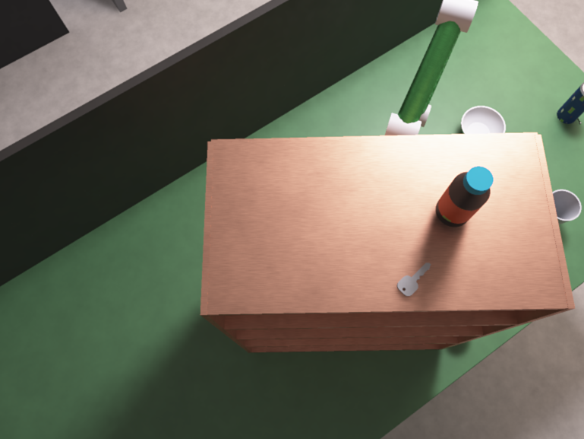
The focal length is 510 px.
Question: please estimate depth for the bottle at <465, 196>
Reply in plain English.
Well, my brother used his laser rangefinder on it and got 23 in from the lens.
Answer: Along the camera's viewing axis, the bottle at <465, 196> is 23 in out.

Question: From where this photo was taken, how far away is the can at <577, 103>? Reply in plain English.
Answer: Relative to the camera, the can at <577, 103> sits at a depth of 51.8 in.

